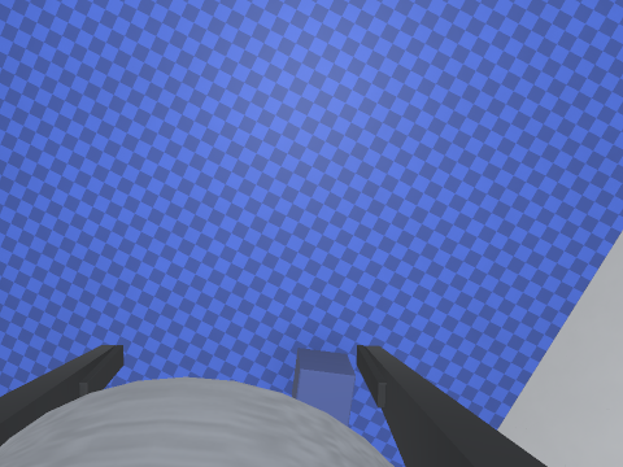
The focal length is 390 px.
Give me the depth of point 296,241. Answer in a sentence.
Along the camera's viewing axis, point 296,241 is 31.6 centimeters out.
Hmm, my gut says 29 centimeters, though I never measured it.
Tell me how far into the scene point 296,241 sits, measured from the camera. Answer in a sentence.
The camera sees point 296,241 at a depth of 31.6 centimeters.
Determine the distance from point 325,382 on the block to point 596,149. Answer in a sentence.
The segment joining point 325,382 on the block and point 596,149 has a length of 27.6 centimeters.
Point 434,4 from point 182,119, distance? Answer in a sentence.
The direct distance between point 434,4 and point 182,119 works out to 21.2 centimeters.
